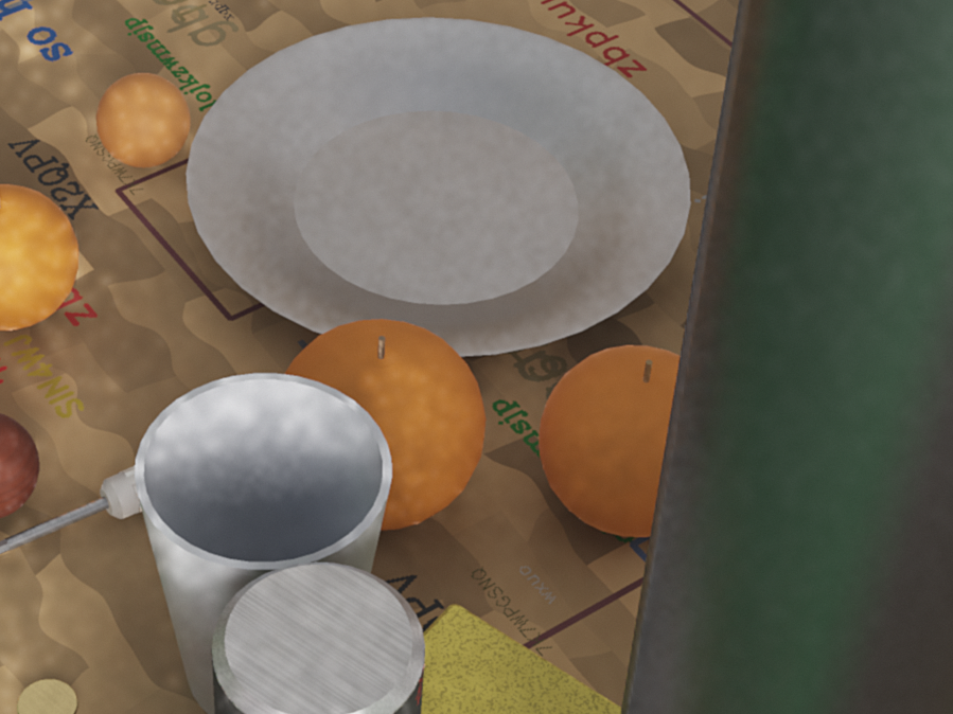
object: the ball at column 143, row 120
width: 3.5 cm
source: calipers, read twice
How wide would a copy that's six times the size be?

21 cm

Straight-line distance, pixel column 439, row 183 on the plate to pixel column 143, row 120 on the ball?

approx. 11.5 cm

